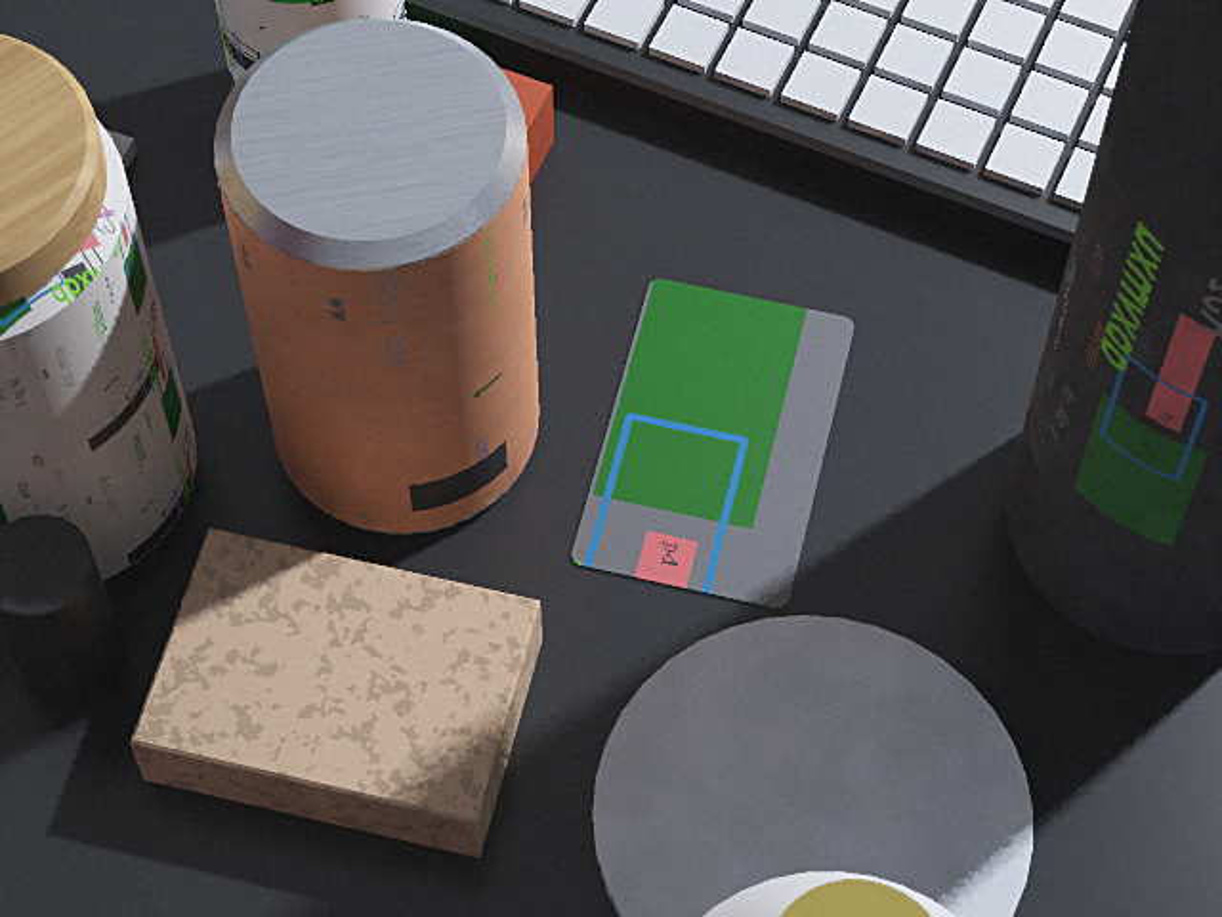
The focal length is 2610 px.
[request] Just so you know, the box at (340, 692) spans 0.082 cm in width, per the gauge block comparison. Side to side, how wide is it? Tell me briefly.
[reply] It looks closer to 0.082 m, so I'd double-check that 0.082 cm.
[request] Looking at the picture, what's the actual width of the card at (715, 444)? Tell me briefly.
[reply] Looks like 0.053 m.
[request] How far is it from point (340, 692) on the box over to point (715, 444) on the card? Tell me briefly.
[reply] Straight line: 0.119 m.
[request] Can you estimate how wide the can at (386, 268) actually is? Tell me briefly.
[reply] 0.065 m or so.
